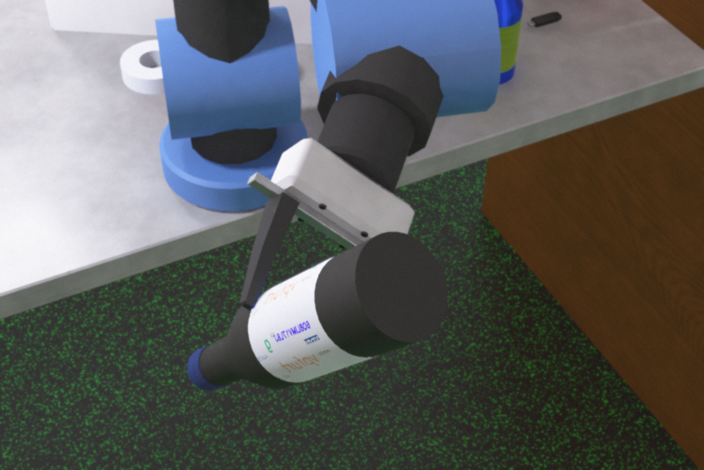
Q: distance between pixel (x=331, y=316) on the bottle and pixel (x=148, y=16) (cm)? Just about 70.8 centimetres.
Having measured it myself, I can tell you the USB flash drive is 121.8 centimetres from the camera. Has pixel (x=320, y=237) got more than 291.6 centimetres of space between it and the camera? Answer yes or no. no
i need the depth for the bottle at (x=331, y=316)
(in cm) 58 centimetres, roughly.
